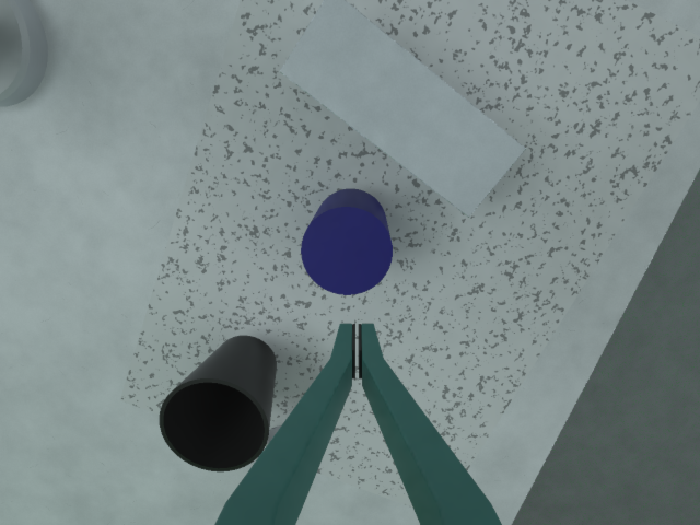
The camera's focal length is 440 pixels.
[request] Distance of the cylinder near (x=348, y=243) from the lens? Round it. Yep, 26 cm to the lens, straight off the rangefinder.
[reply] 26 cm
